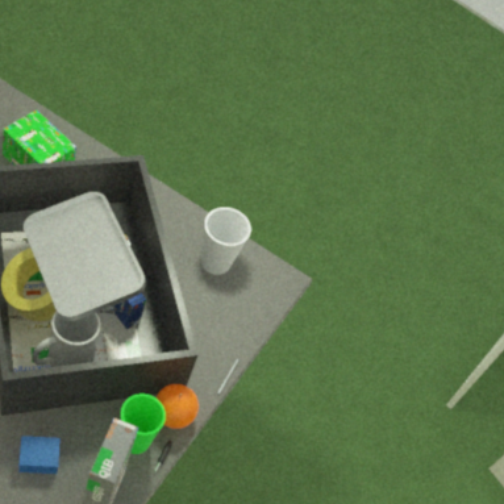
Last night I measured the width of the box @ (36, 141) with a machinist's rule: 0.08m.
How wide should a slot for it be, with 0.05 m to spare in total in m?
That comes to 0.13 m.
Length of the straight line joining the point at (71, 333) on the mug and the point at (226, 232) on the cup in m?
0.25 m
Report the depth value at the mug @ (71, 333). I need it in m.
1.24 m from the camera.
